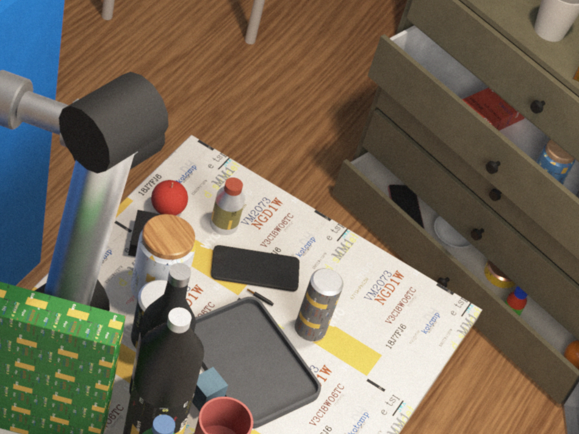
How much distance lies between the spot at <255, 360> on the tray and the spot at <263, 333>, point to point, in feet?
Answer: 0.2 ft
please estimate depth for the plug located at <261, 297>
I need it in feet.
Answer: 7.3 ft
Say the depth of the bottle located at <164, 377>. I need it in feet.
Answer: 6 ft
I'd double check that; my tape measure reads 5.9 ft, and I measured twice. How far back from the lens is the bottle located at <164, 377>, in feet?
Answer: 5.9 ft
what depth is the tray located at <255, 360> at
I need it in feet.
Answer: 6.9 ft
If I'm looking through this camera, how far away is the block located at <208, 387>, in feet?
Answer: 6.6 ft
